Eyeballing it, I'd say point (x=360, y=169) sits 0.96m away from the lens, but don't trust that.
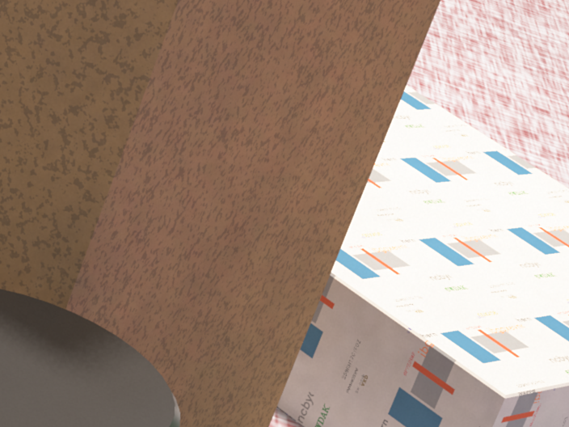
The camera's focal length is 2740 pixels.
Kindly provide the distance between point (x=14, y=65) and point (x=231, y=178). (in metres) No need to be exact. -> 0.09m
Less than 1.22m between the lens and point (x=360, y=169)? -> Yes
